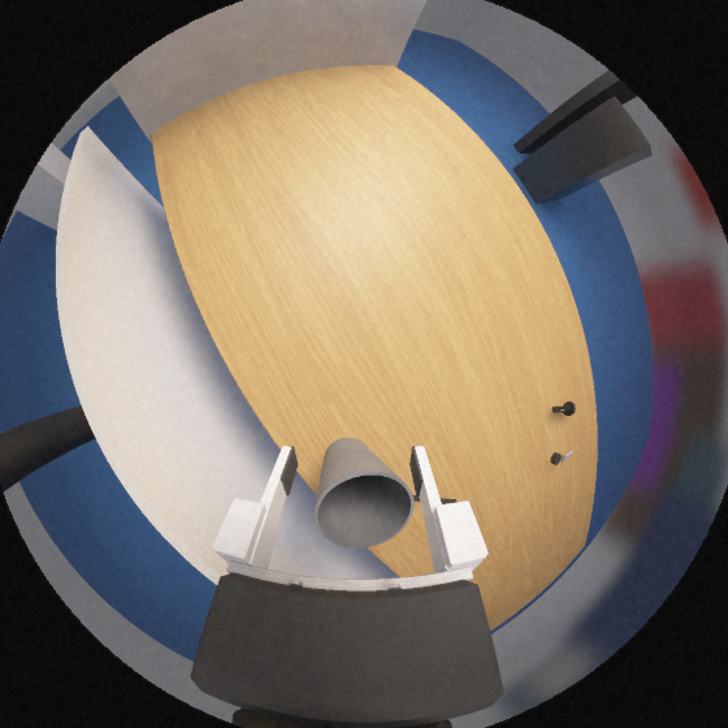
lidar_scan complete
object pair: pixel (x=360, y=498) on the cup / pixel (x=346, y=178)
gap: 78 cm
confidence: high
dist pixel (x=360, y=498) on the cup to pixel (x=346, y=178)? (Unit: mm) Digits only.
780
